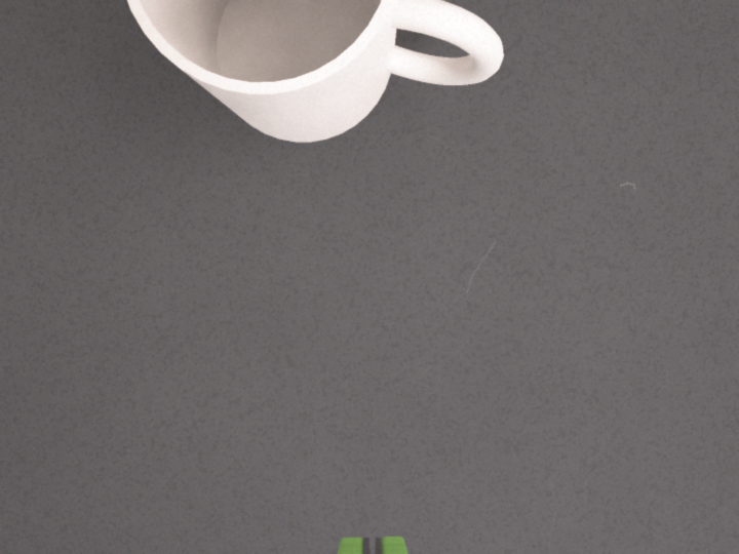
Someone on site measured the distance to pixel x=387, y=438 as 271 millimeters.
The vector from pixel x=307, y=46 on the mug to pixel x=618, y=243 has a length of 135 millimeters.
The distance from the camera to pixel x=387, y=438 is 271 millimeters.
